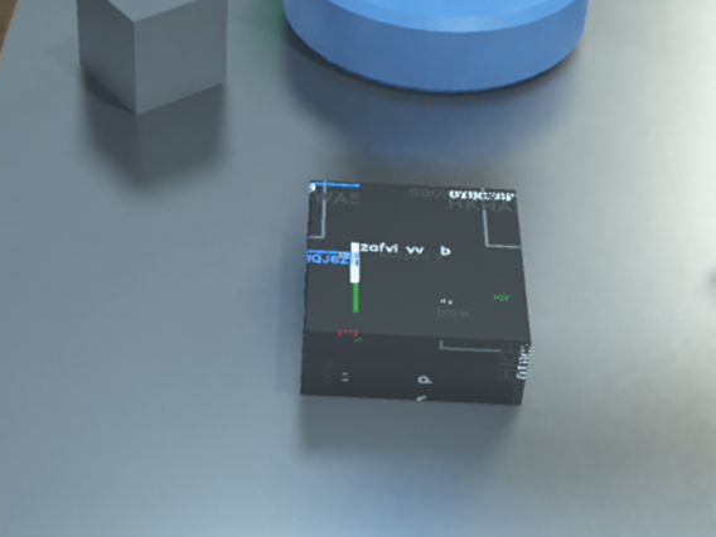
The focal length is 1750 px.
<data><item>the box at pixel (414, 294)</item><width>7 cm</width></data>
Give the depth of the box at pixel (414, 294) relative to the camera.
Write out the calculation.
Actual size = 7.0 cm, as given
Endpoints: (305, 287), (526, 297)
Size in the image = √((526 − 305)² + (297 − 287)²) = 221 px
Distance from the camera = focal length × actual size ÷ size in the image = 1750 × 7.0 ÷ 221 = 55.4 cm
